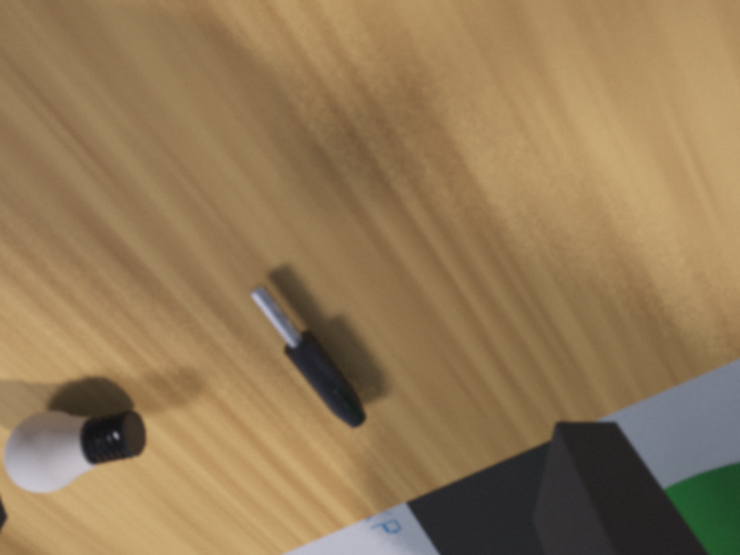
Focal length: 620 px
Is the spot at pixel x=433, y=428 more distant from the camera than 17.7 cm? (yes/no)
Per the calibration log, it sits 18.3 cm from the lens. Yes.
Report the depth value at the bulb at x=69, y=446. ~16 cm.
